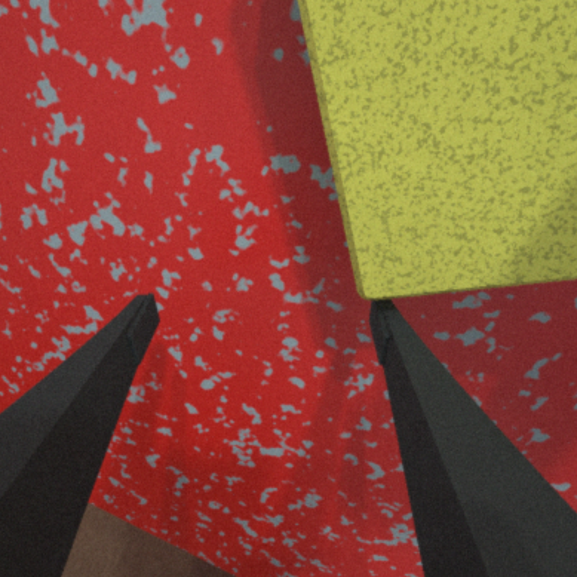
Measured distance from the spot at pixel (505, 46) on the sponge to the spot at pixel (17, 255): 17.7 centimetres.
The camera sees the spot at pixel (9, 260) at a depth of 15.6 centimetres.
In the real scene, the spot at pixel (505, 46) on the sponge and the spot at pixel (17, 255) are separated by 17.7 centimetres, point to point.
